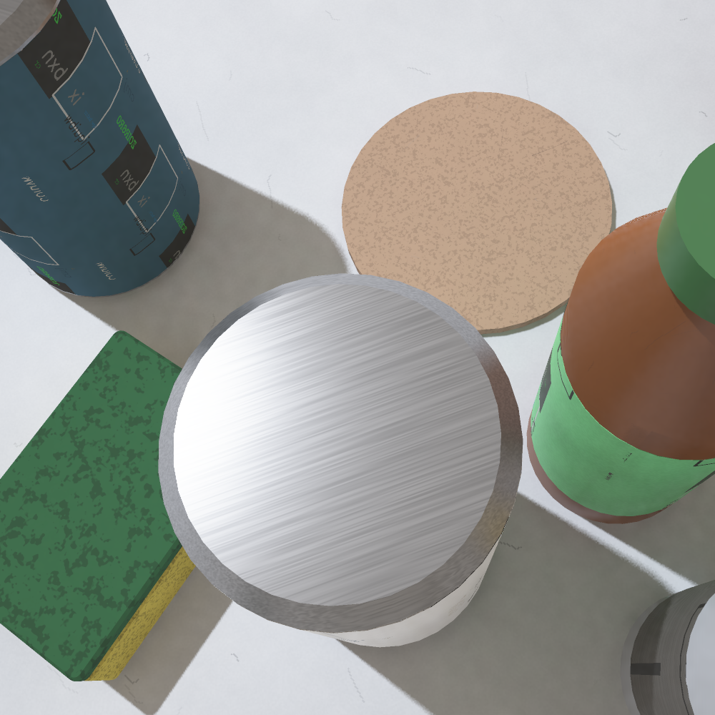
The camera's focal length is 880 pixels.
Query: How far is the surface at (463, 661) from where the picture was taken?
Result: 0.255 m or so.
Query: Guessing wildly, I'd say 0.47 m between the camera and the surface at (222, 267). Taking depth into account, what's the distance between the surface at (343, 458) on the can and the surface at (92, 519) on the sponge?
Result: Just about 0.123 m.
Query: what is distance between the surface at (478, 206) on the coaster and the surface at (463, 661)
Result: Just about 0.147 m.
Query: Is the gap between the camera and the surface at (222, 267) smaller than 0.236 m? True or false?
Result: False.
